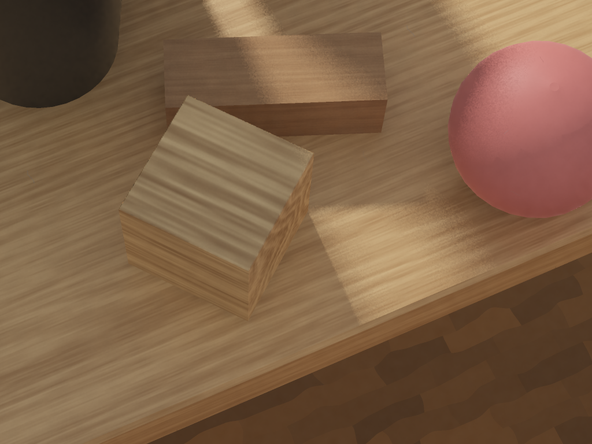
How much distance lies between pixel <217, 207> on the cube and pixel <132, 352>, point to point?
My estimate is 7.1 cm.
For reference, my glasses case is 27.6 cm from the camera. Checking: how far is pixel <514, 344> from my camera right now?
146.3 cm.
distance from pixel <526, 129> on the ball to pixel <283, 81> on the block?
My estimate is 9.9 cm.
